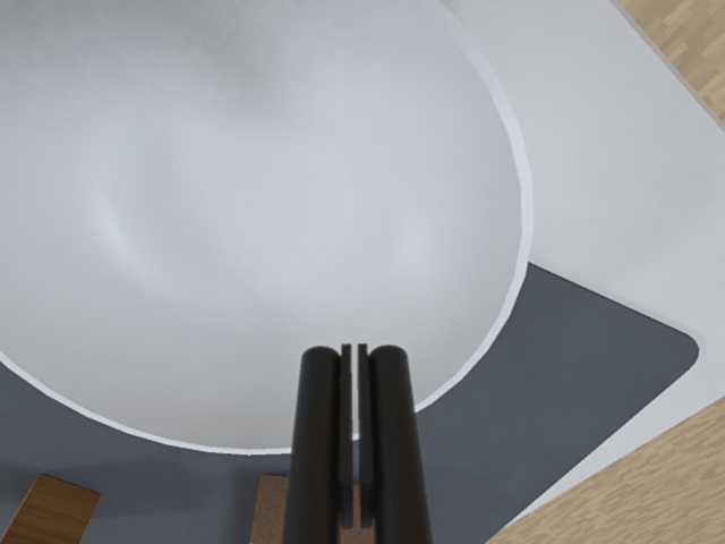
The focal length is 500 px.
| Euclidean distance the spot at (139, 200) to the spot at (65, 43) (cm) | 5.3 |
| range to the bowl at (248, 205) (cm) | 17.1 |
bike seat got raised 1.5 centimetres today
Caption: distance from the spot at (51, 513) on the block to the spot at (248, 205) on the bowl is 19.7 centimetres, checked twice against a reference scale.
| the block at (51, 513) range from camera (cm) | 24.6 |
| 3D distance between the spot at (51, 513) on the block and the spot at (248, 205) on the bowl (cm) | 19.7 |
